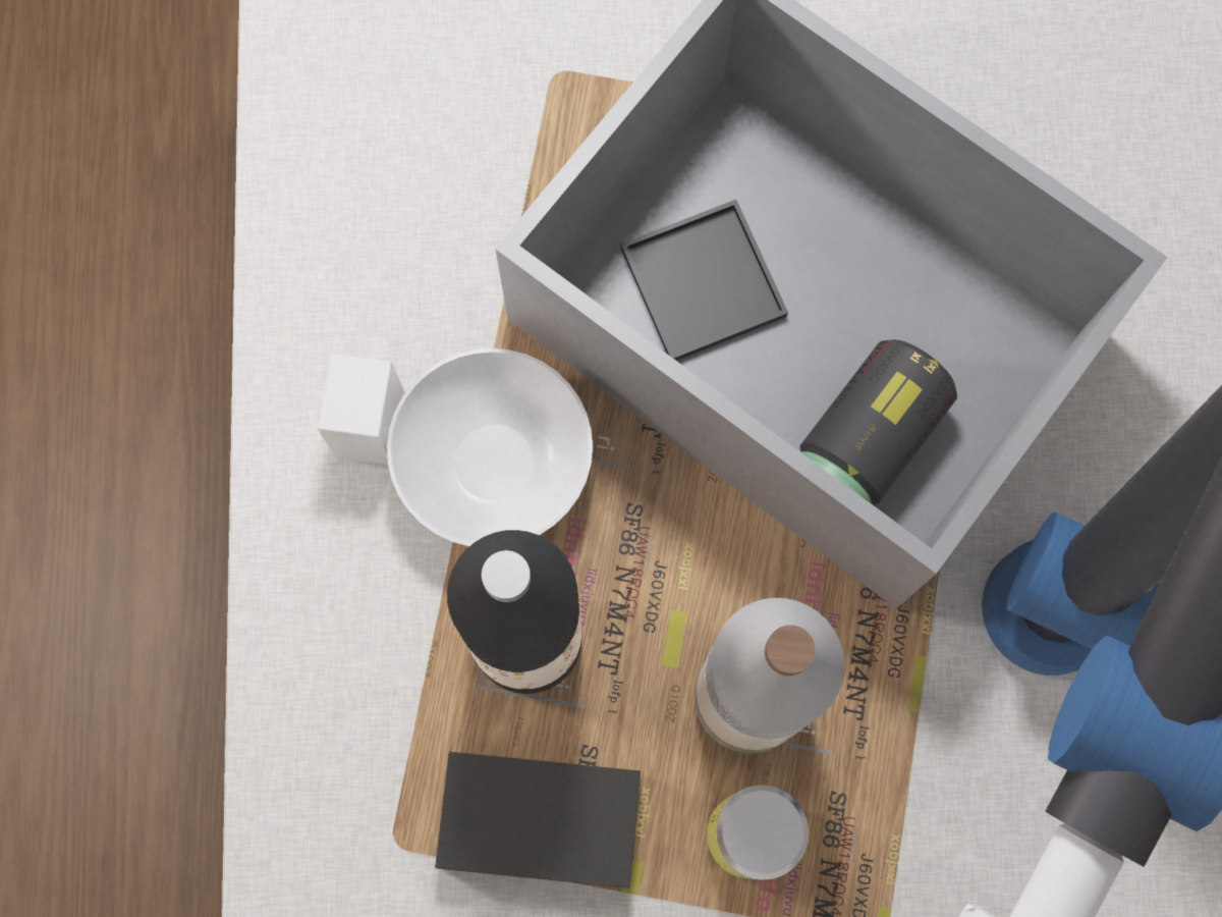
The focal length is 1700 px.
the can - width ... 3 in.
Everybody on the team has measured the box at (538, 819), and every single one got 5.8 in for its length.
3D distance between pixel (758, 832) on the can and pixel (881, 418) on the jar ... 13.2 in.
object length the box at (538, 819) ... 5.8 in.
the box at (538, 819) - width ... 3.4 in.
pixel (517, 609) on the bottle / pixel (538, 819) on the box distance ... 10.8 in.
